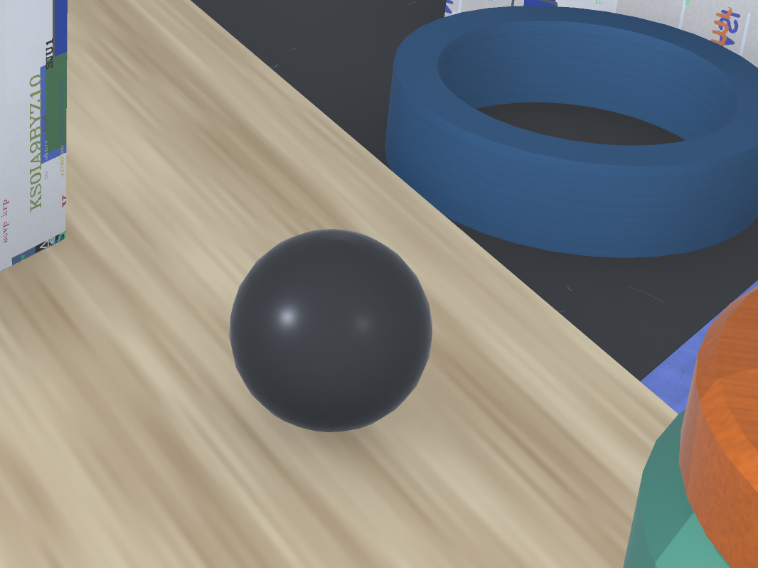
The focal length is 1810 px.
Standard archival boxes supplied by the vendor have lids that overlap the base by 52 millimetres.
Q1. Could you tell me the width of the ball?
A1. approx. 36 millimetres

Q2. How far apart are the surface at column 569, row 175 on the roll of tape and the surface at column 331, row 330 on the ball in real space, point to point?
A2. approx. 121 millimetres

